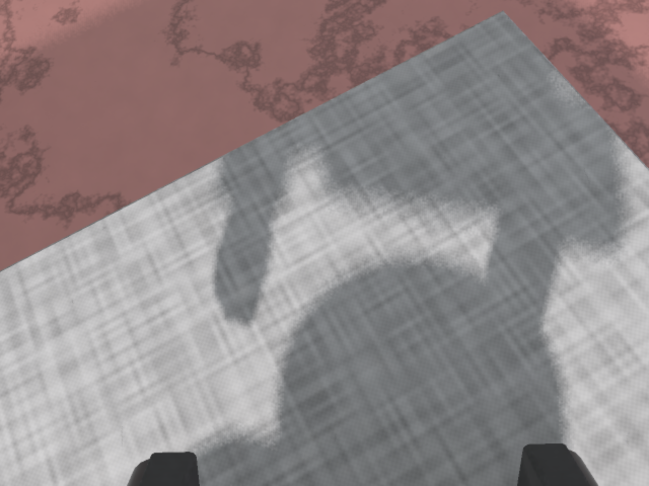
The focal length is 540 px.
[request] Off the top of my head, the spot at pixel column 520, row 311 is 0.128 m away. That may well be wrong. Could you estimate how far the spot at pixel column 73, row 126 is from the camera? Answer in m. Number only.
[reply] 1.027
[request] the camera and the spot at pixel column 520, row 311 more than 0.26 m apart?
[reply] no
